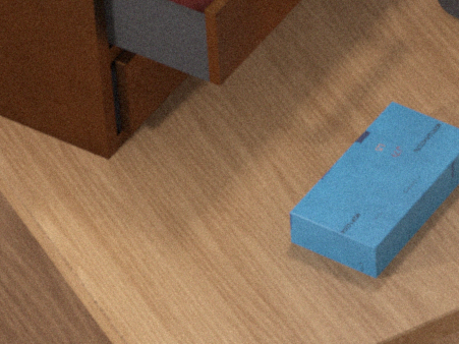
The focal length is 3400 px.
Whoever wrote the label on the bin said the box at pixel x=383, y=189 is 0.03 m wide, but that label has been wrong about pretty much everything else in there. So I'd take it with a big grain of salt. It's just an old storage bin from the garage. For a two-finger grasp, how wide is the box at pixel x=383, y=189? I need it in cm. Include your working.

Distance ~ 322.5 cm
Edges: (344, 153), (423, 223)
Apparent size = sqrt((423 - 344)**2 + (223 - 153)**2) = 106 px
Actual size = distance * apparent size / focal length = 322.5 * 106 / 3400 = 10.1 cm
